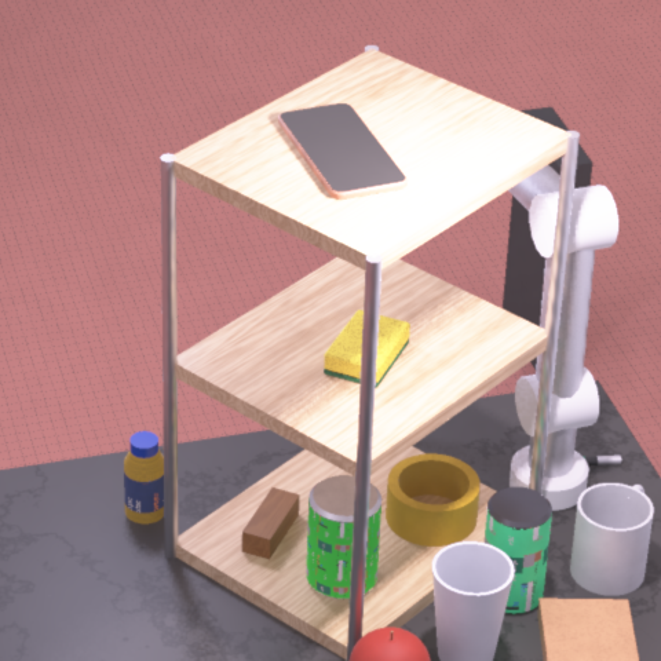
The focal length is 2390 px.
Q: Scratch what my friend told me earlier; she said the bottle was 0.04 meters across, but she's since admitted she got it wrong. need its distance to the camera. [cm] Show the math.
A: Physical size ≈ 4.1 cm
Edge pixels: (124, 477), (163, 477)
Apparent size = 163 − 124 = 39 px
Depth = focal length × physical size / apparent size = 2390 × 4.1 / 39 = 251.3 cm
